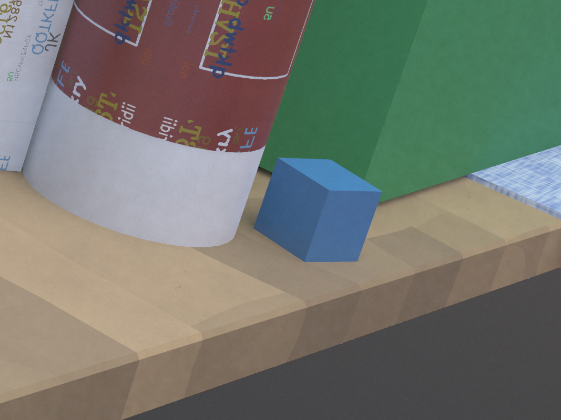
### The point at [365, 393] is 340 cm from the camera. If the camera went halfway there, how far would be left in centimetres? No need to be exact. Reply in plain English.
That would be 170 cm.

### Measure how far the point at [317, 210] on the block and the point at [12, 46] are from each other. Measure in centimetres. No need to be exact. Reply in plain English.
A straight line from the point at [317, 210] on the block to the point at [12, 46] would be 14 cm long.

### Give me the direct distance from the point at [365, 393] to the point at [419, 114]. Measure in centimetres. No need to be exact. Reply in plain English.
A straight line from the point at [365, 393] to the point at [419, 114] would be 232 cm long.

